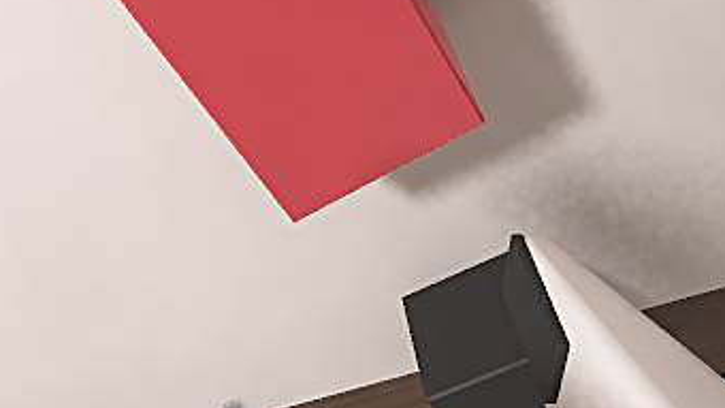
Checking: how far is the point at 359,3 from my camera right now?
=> 22.3cm
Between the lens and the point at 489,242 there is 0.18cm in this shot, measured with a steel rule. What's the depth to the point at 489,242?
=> I think there's been a mix-up: it looks like 34cm, not 0.18cm.
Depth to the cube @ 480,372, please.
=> 30.7cm
